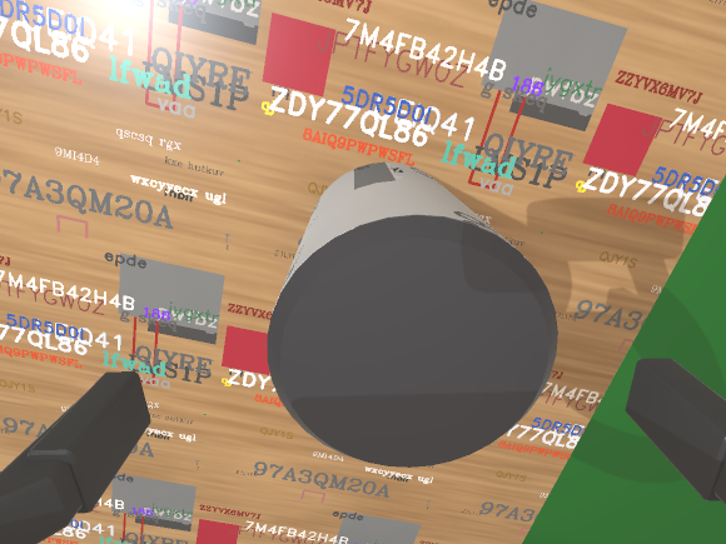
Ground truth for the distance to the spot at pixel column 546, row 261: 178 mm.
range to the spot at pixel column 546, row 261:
178 mm
